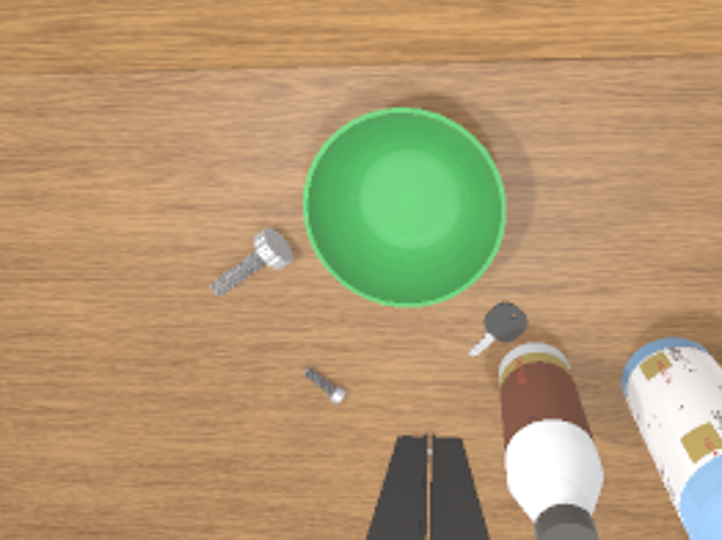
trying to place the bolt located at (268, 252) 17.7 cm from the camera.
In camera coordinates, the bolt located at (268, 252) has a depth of 39.8 cm.
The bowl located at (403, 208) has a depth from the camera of 39.5 cm.
